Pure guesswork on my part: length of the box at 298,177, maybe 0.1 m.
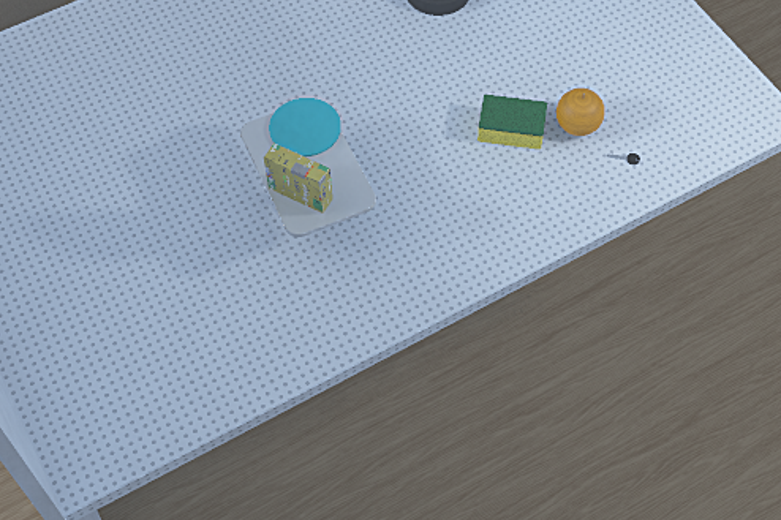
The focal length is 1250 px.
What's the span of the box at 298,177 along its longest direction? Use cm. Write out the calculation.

Depth: about 169.6 cm
Endpoints: (264, 162), (331, 193)
Apparent size = sqrt((331 - 264)^2 + (193 - 162)^2) = 74 px
Real size = depth * apparent size / focal length = 169.6 * 74 / 1250 = 10.0 cm
